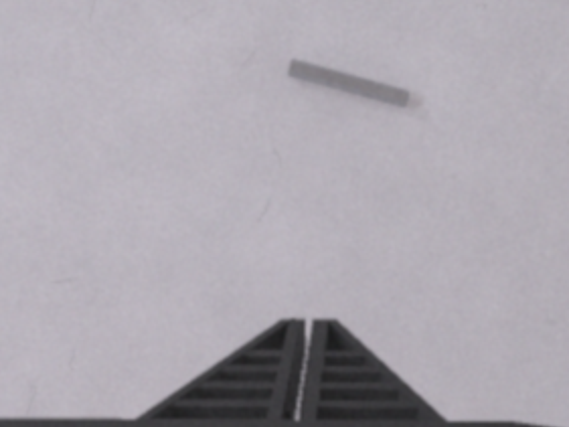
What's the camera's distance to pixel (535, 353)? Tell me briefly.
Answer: Relative to the camera, pixel (535, 353) sits at a depth of 42.6 centimetres.
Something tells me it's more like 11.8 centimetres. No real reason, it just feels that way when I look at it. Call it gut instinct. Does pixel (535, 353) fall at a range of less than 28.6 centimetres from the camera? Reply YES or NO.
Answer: NO.
